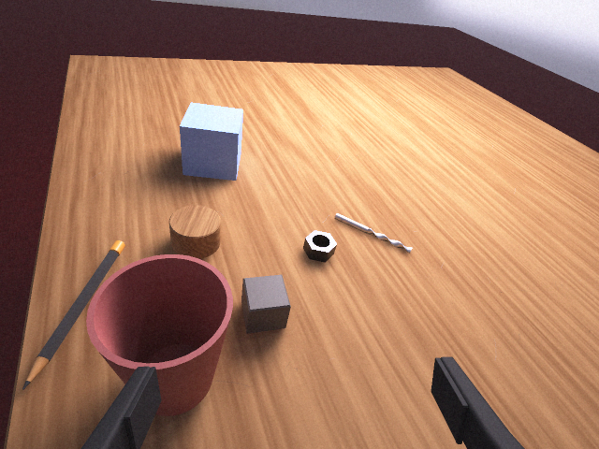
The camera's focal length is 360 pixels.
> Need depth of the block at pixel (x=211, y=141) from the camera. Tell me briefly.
It's about 365 mm away.
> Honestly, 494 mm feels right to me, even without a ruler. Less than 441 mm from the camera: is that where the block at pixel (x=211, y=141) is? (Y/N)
Y
